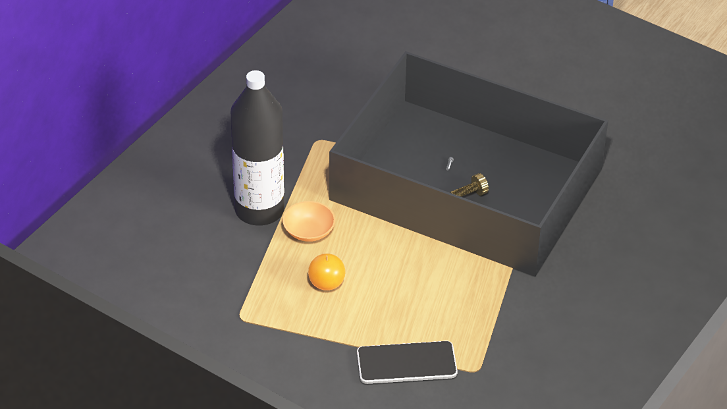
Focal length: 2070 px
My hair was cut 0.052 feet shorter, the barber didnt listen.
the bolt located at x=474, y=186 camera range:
12.1 feet
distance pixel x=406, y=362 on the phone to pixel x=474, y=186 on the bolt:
1.4 feet
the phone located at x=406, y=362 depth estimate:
11.2 feet
